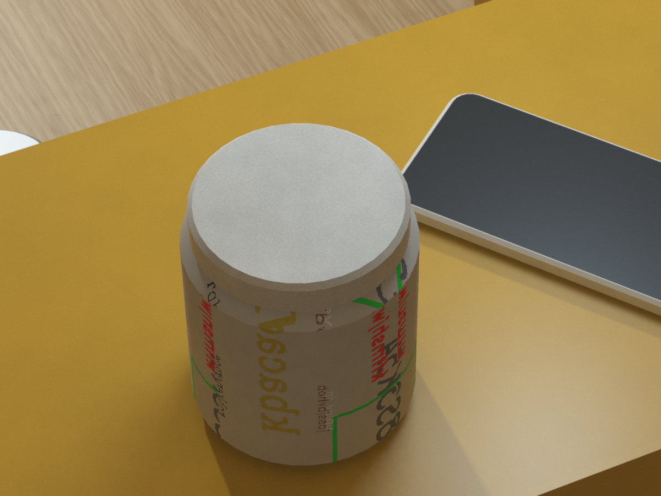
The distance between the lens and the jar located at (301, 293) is 81 centimeters.
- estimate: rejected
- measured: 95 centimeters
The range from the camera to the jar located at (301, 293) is 95 centimeters.
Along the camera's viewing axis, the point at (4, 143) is 167 centimeters out.
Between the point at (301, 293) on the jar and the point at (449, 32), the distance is 31 centimeters.
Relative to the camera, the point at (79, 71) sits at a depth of 178 centimeters.
